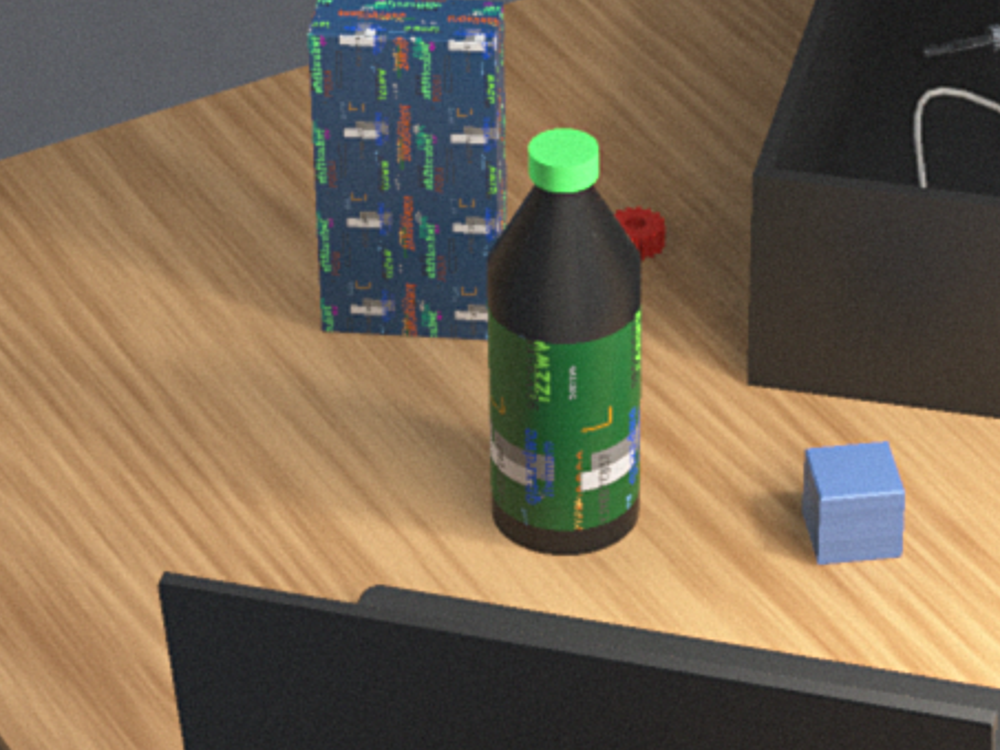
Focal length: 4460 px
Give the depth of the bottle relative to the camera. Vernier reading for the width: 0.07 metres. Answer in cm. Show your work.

Physical size = 7.0 cm (as stated)
Edges: (488, 341), (639, 341)
Size in pixels = 639 − 488 = 151 px
Distance from the camera = focal length × physical size / size in pixels = 4460 × 7.0 / 151 = 206.8 cm
